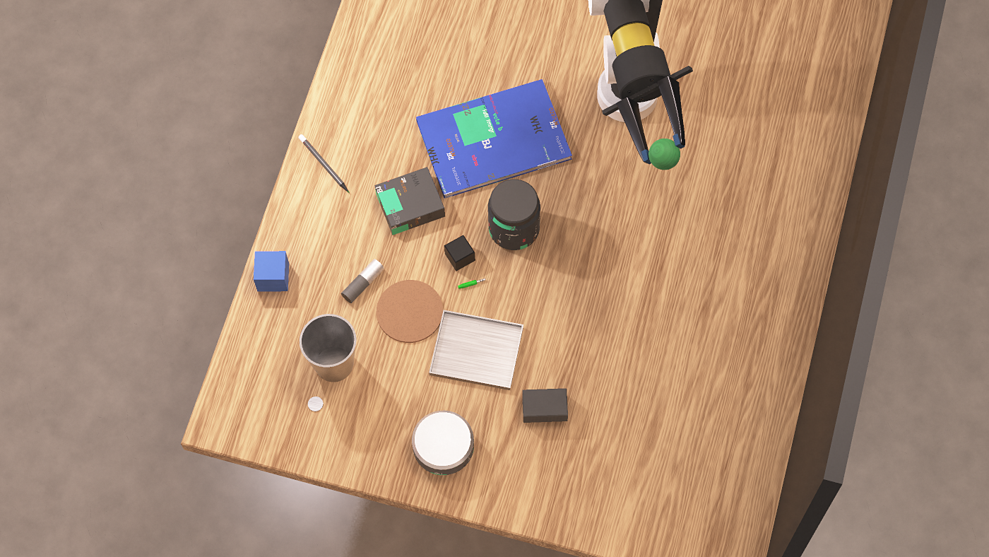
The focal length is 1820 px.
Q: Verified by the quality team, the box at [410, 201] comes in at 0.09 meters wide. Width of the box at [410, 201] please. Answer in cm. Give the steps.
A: True span ~ 9.0 cm (from the question)
There's nothing to calculate: the width is 9.0 cm.
